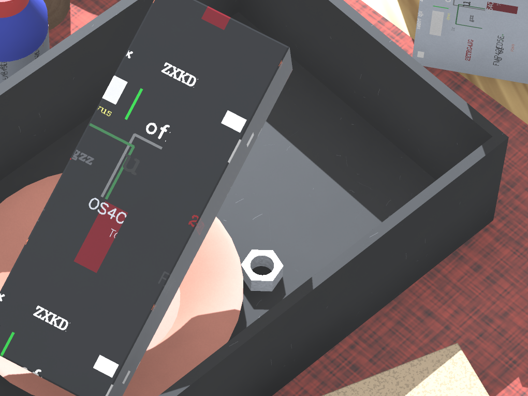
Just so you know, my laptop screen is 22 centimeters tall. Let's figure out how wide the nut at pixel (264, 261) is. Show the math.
Distance from the camera ≈ 137.3 cm
Opposite edges: (241, 269), (282, 271)
Size in the image = √((282 − 241)² + (271 − 269)²) = 41 px
Focal length ≈ 2630 px
Real size = distance from the camera × size in the image ÷ focal length = 137.3 × 41 ÷ 2630 = 2.1 cm
